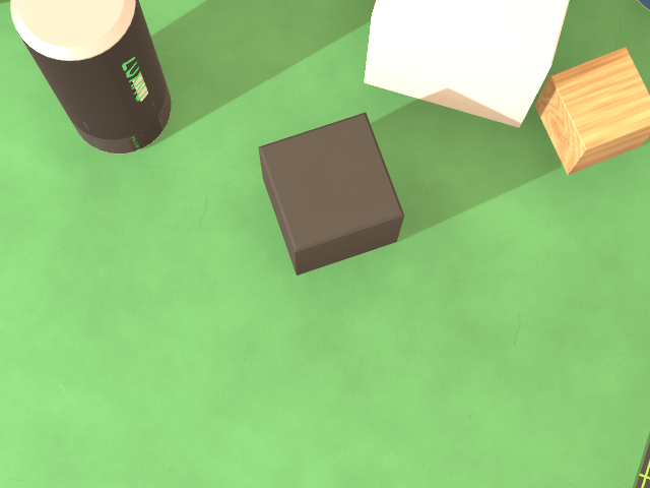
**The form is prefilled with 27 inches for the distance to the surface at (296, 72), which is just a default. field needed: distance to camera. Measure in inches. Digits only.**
24.4

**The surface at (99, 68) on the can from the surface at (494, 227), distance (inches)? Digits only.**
8.8

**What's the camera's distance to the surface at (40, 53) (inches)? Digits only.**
19

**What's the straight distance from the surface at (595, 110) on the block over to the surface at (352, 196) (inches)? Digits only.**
5.2

